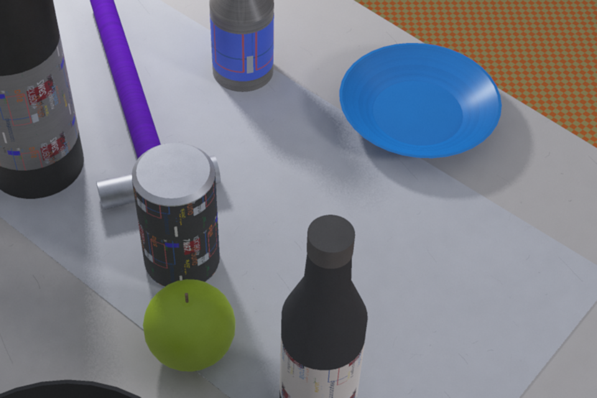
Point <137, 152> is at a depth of 38.7 inches.
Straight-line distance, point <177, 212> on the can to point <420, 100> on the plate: 13.3 inches.
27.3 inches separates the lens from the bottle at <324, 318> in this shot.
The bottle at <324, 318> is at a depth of 27.3 inches.
